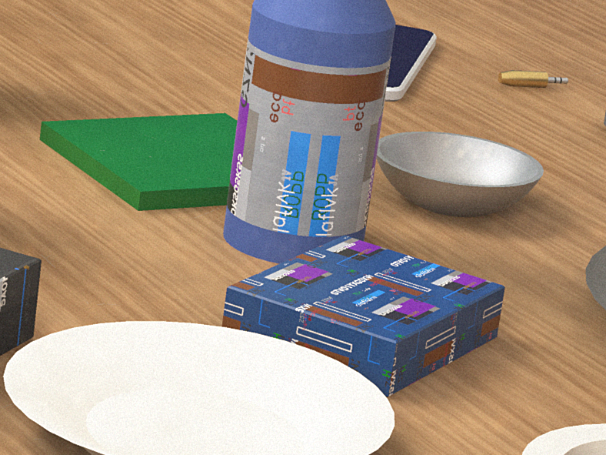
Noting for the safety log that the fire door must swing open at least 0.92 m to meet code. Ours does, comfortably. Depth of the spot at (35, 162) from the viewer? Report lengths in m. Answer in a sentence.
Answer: The z-distance from the camera to the spot at (35, 162) is 1.43 m.
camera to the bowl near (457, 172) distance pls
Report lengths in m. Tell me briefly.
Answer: The camera depth at the bowl near (457, 172) is 1.477 m.
